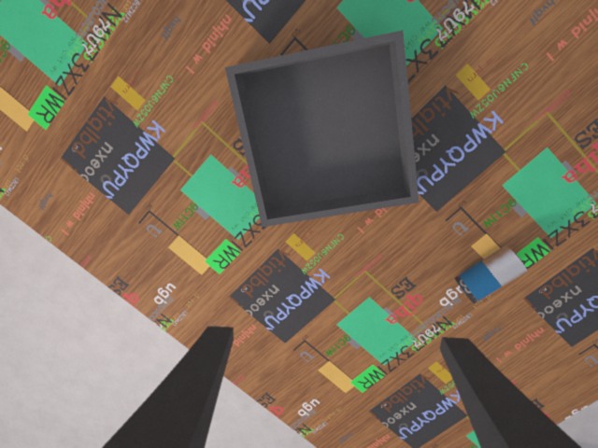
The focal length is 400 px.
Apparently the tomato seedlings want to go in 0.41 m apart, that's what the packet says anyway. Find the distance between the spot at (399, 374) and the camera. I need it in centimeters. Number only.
38.8

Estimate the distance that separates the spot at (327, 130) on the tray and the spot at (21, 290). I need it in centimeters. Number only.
150.3

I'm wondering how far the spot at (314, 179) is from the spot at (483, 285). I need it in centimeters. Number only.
16.2

